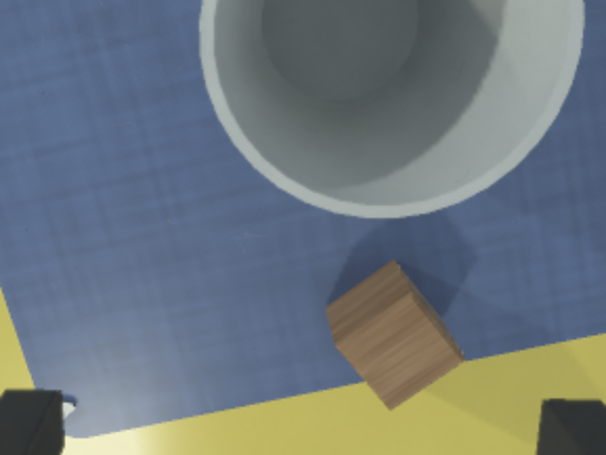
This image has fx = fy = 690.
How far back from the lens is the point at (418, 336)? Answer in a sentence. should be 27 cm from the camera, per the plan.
Seen from the camera, the point at (418, 336) lies at a depth of 23.6 cm.
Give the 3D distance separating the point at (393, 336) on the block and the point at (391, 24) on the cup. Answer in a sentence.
The direct distance between the point at (393, 336) on the block and the point at (391, 24) on the cup works out to 10.2 cm.
